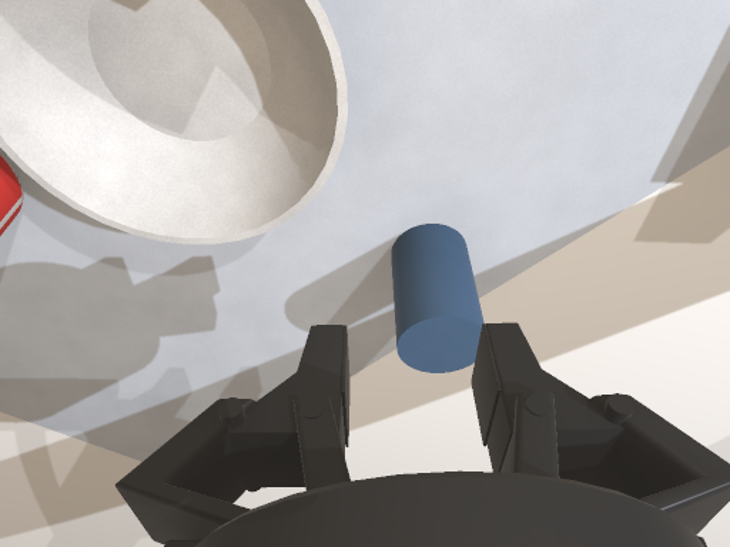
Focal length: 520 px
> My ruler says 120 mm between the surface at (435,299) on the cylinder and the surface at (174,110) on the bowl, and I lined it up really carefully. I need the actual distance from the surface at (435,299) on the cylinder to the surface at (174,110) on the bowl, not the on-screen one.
120 mm
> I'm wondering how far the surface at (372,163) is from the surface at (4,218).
148 mm
